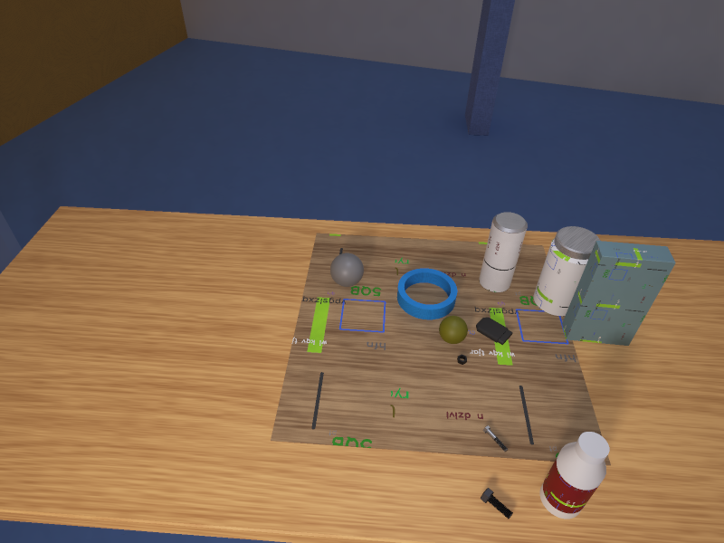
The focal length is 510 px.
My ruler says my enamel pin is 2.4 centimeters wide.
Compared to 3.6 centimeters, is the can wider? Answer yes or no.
yes

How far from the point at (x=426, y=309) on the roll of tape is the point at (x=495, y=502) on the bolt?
Estimated: 29.9 centimeters.

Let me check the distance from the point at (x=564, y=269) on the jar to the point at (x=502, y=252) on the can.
Estimated: 9.4 centimeters.

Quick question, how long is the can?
Around 13.8 centimeters long.

